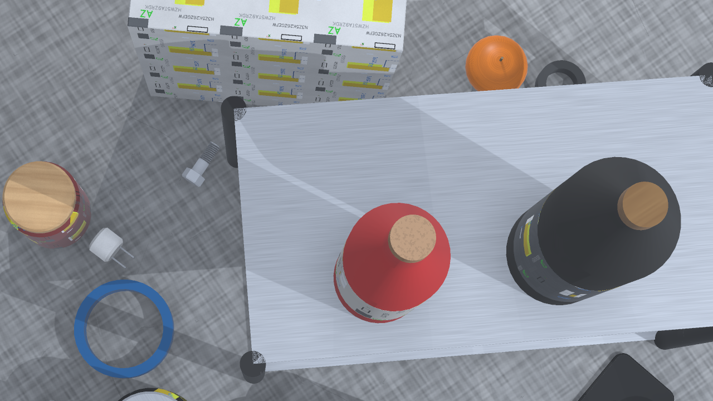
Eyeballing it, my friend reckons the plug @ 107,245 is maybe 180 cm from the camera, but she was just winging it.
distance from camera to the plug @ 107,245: 157 cm
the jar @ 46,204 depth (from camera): 147 cm
